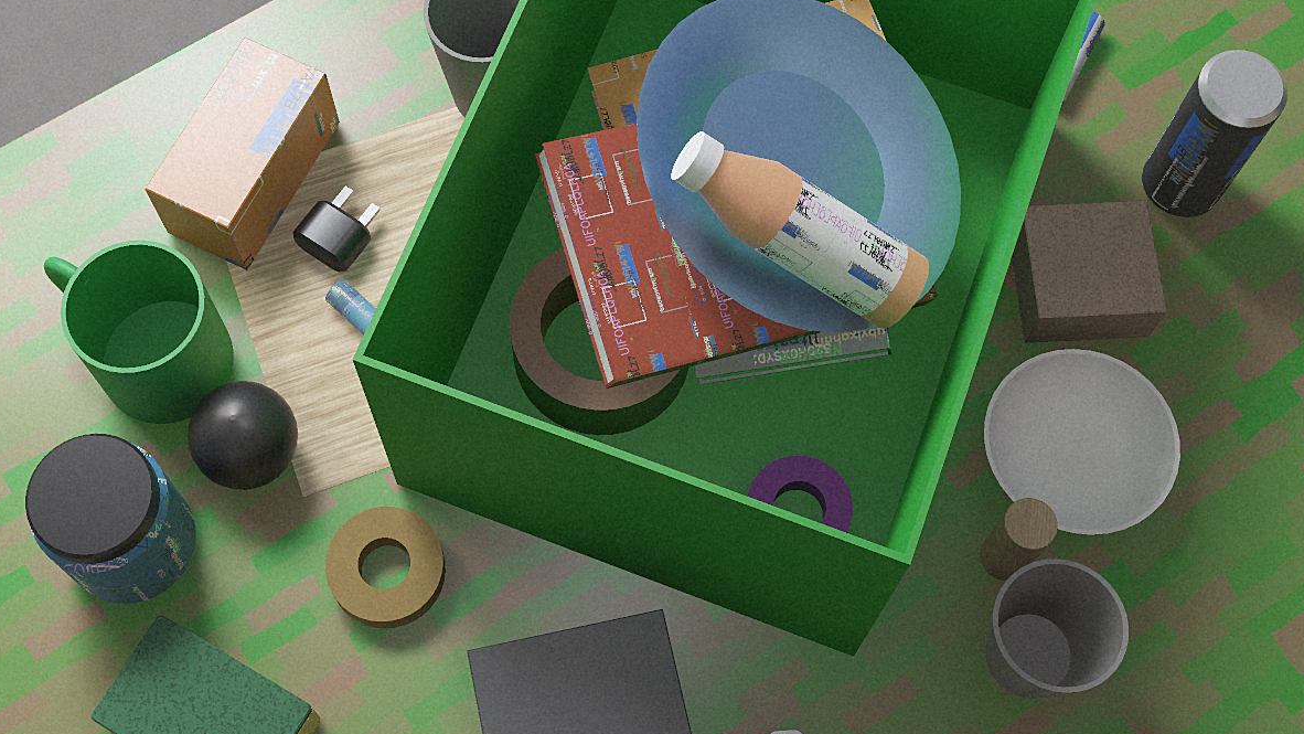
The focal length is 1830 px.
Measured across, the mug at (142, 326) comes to 0.088 meters.
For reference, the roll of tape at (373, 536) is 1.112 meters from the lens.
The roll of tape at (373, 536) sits 1.112 meters from the camera.
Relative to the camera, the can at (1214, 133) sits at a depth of 1.105 meters.
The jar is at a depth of 1.031 meters.
